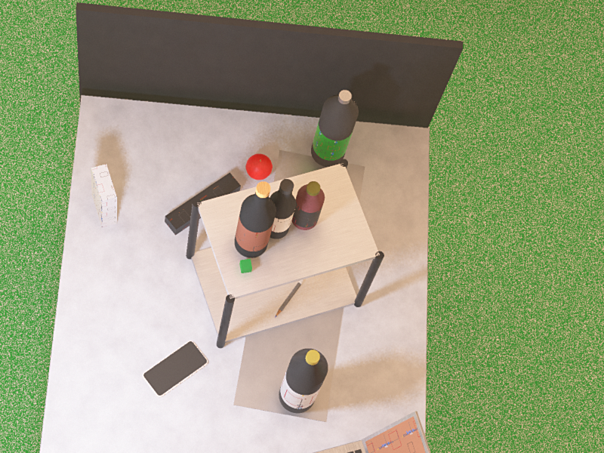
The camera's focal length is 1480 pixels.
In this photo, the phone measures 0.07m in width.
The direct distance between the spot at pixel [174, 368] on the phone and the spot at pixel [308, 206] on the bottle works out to 0.55m.
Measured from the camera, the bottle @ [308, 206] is 3.1m away.
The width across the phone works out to 0.07m.
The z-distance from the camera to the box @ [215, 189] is 3.53m.
